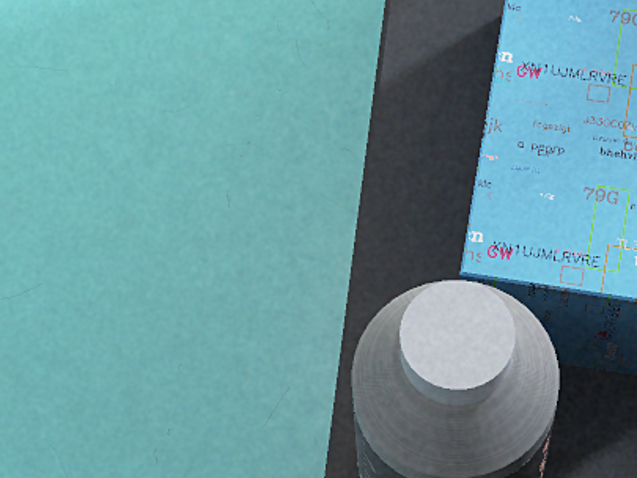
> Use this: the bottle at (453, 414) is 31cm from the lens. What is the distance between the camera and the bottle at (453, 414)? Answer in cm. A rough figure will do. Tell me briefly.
The camera sees the bottle at (453, 414) at a depth of 31cm.
